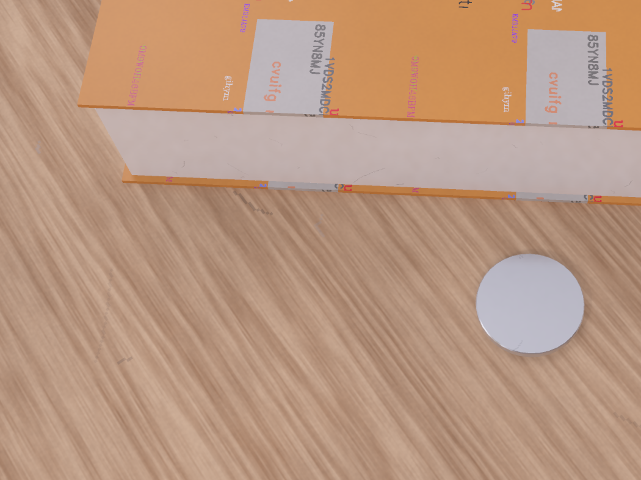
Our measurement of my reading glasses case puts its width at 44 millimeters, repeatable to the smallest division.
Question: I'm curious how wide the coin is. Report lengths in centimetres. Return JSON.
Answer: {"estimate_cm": 2.2}

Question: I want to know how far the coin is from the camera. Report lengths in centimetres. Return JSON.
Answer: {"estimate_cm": 21.4}

